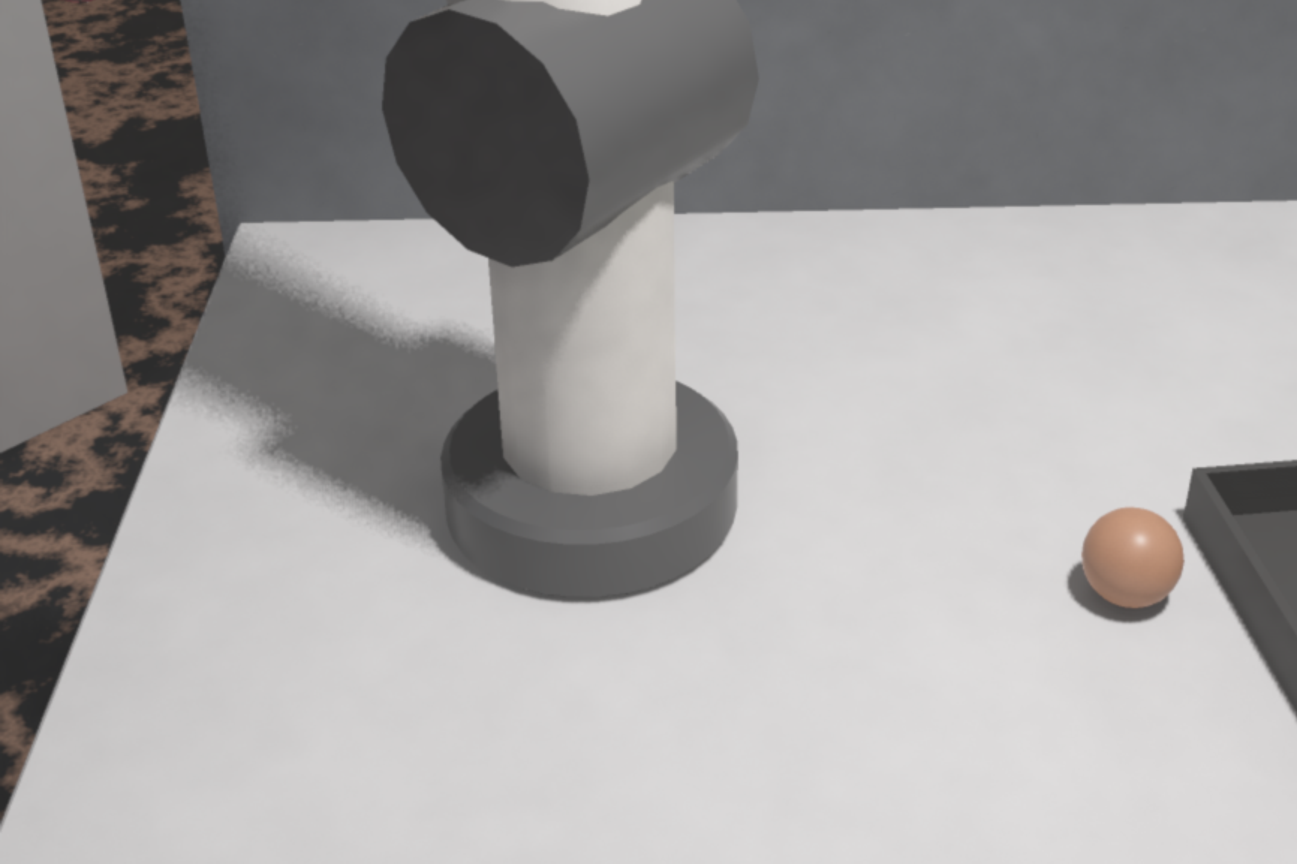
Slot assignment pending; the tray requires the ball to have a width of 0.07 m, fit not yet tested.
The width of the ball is 0.04 m.
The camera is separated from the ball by 0.65 m.
